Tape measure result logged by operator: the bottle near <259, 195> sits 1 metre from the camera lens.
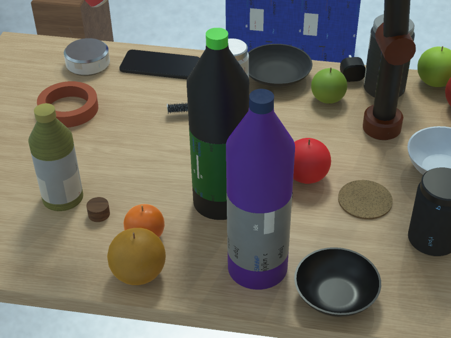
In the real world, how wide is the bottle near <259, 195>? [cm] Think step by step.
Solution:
Depth ≈ 100.0 cm (as stated)
Opposite edges: (227, 189), (292, 189)
Size in pixels = 292 − 227 = 65 px
Focal length ≈ 780 px
Physical size = depth × size in pixels ÷ focal length = 100.0 × 65 ÷ 780 = 8.3 cm
